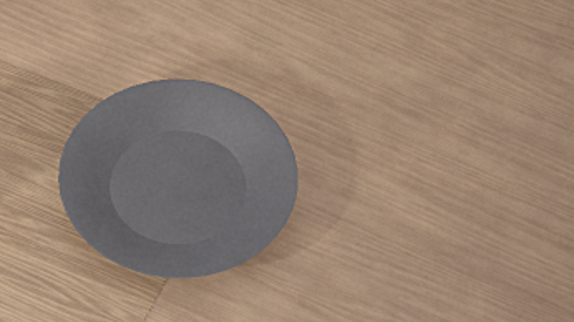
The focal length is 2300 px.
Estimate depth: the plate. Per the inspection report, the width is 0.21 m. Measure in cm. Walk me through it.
Actual size ≈ 21.0 cm (as stated)
Edge pixels: (58, 178), (297, 178)
Size in pixels = 297 - 58 = 239 px
Distance from the camera = focal length * actual size / size in pixels = 2300 * 21.0 / 239 = 202.1 cm
